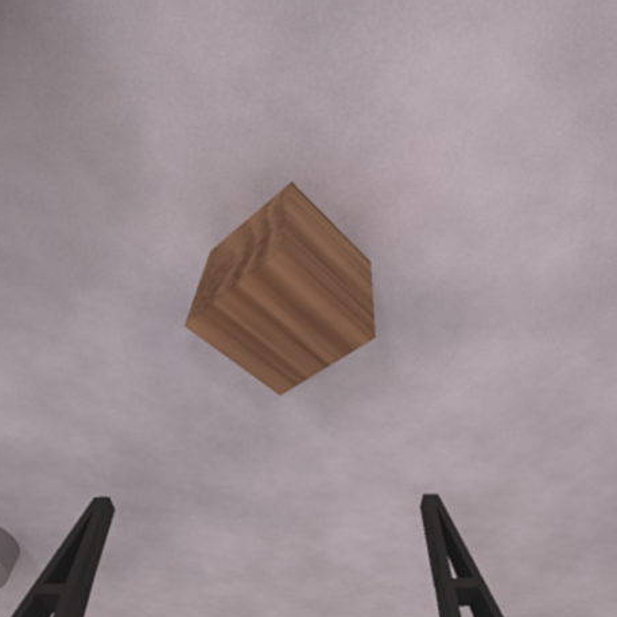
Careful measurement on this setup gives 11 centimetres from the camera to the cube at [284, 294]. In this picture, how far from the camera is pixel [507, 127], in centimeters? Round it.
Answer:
Seen from the camera, pixel [507, 127] lies at a depth of 12 centimetres.
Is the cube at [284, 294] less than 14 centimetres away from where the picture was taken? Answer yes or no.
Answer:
yes
